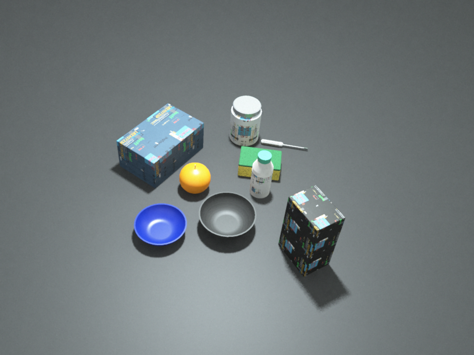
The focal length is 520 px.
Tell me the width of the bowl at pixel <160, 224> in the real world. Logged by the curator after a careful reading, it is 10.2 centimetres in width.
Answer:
10.2 centimetres
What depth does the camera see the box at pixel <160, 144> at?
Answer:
Roughly 109.9 centimetres
